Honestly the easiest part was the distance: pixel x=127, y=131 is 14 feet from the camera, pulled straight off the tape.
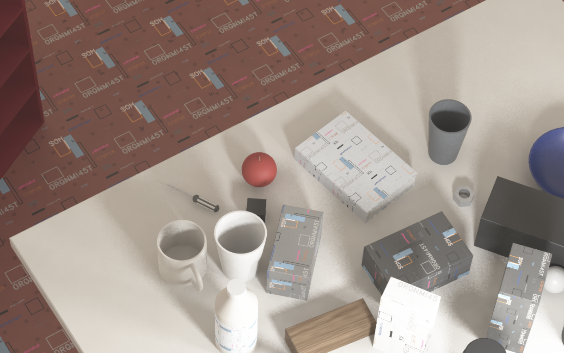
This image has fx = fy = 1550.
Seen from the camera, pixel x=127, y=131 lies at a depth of 14 feet.
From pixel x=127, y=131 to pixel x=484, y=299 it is 5 feet.
